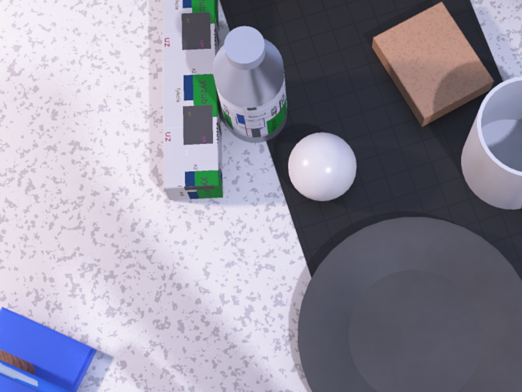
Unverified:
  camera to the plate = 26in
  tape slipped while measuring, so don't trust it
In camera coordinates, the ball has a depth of 33.7in.
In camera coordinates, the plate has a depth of 34.3in.
